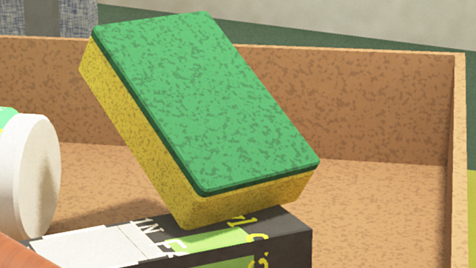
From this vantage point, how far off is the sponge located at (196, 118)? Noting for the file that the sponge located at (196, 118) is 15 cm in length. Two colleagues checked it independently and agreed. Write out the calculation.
Actual size ≈ 15.0 cm (as stated)
Opposite edges: (137, 20), (260, 209)
Size in the image = √((260 − 137)² + (209 − 20)²) = 225 px
Focal length ≈ 1100 px
Depth = focal length × actual size ÷ size in the image = 1100 × 15.0 ÷ 225 = 73.3 cm
